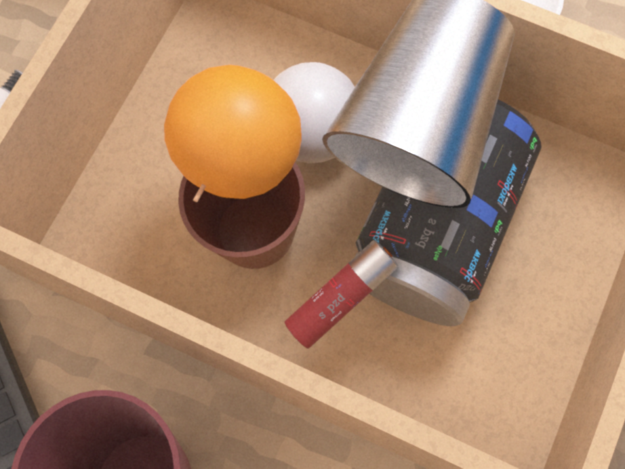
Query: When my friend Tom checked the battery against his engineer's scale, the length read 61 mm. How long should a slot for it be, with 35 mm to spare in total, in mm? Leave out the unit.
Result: 96
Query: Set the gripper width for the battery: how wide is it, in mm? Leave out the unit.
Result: 17
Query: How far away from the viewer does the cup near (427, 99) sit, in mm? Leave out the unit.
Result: 418
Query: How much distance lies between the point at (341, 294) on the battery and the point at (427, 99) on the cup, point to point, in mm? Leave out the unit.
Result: 104
